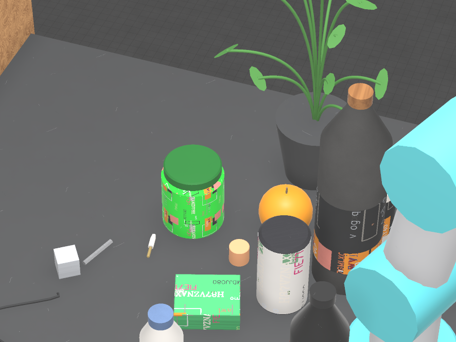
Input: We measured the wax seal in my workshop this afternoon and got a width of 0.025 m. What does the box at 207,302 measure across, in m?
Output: 0.08
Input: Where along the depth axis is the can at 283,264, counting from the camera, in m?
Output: 1.85
